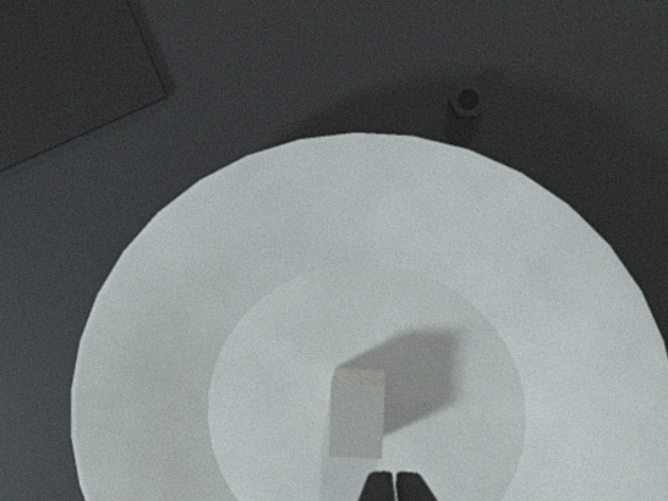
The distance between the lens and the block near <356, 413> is 0.214 metres.
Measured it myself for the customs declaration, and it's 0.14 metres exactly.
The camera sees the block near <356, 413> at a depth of 0.14 metres.
